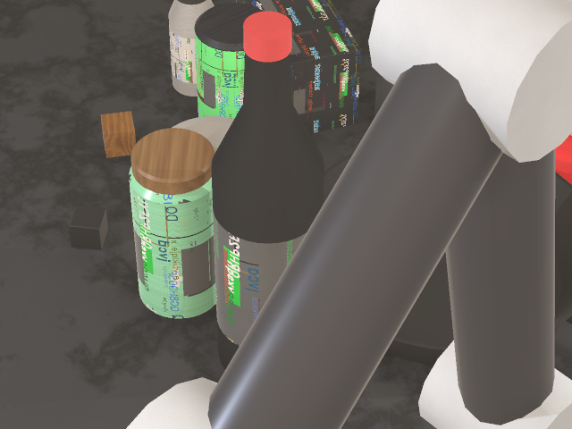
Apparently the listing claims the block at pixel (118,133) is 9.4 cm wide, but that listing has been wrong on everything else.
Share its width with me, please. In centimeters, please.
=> 2.7
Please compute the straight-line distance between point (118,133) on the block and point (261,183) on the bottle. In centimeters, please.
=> 33.3
